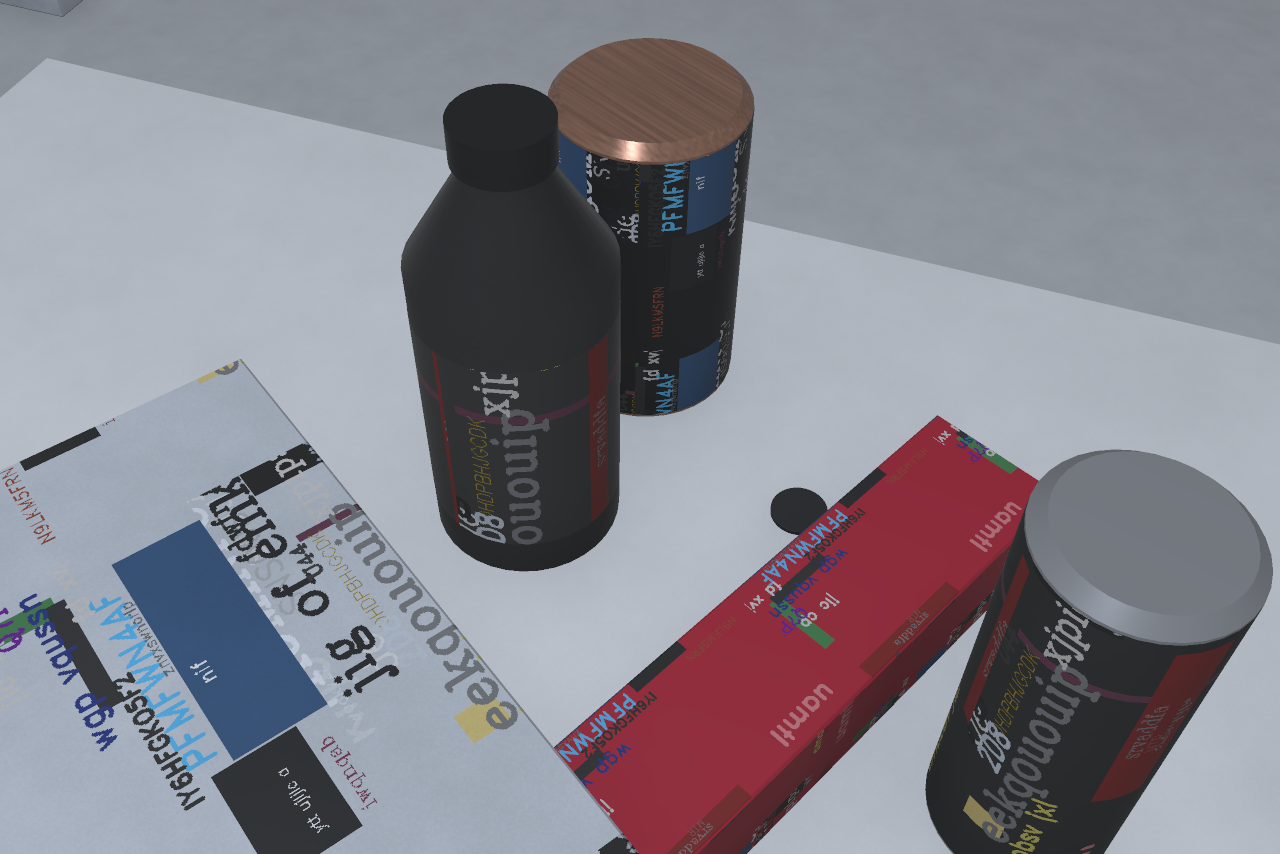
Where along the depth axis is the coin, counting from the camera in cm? roughly 45.8 cm
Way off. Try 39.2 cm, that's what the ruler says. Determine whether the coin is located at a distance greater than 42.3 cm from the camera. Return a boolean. false
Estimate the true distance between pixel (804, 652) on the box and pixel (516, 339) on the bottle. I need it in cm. roughly 10.3 cm
